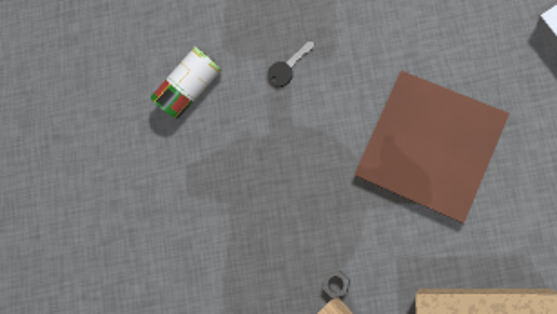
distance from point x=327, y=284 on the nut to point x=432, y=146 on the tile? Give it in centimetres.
11.7 centimeters

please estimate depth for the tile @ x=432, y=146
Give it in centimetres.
42.5 centimeters

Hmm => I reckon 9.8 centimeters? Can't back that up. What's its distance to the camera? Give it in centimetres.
42.5 centimeters

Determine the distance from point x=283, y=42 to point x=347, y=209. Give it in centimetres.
13.5 centimeters

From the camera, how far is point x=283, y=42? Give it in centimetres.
47.5 centimeters

